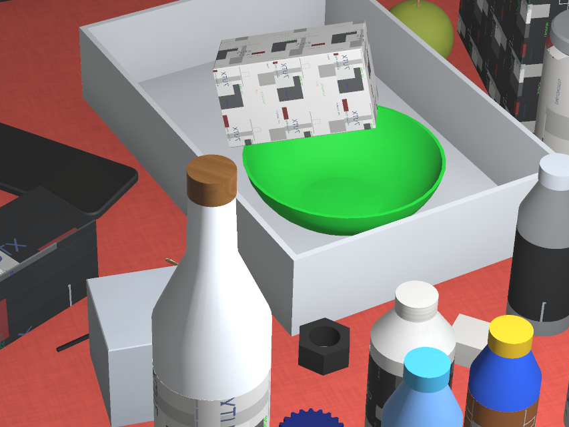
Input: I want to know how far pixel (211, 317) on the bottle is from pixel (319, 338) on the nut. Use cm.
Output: 30.5 centimeters
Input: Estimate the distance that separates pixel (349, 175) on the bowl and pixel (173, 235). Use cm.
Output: 16.9 centimeters
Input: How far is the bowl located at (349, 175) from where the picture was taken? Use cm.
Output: 161.1 centimeters
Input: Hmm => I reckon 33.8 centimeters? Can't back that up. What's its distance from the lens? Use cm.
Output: 161.1 centimeters
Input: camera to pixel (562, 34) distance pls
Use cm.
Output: 153.5 centimeters
